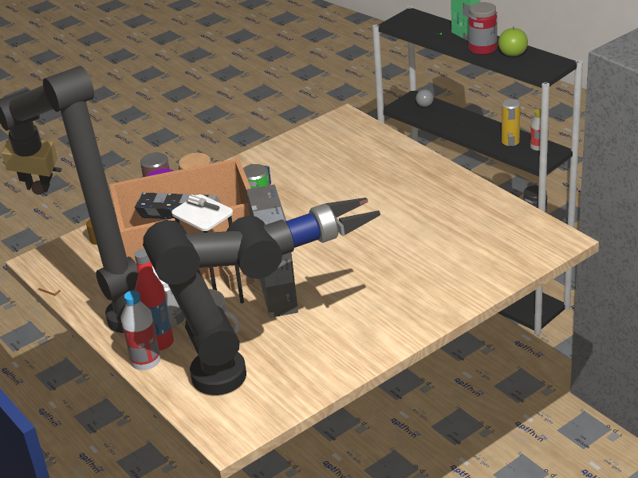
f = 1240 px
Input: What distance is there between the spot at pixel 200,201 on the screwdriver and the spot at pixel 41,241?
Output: ~2.07 m
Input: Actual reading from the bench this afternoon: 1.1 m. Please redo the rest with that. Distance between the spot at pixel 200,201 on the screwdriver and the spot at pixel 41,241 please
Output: 1.1 m
